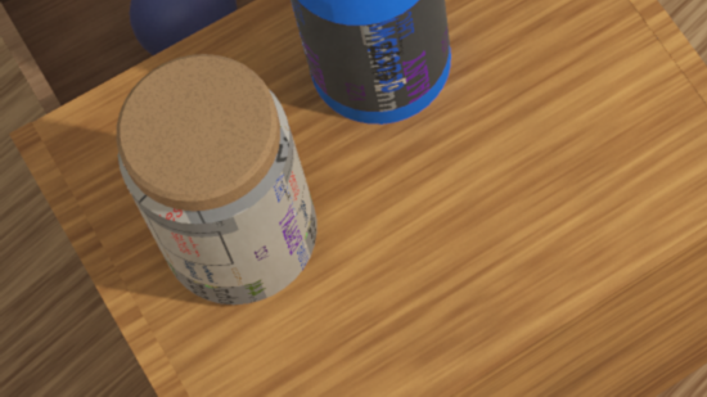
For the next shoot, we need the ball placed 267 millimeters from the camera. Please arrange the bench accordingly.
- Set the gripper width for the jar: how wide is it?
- 67 millimeters, roughly.
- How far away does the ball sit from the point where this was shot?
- Approximately 1033 millimeters.
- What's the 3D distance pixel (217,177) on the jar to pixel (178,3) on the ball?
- Approximately 264 millimeters.
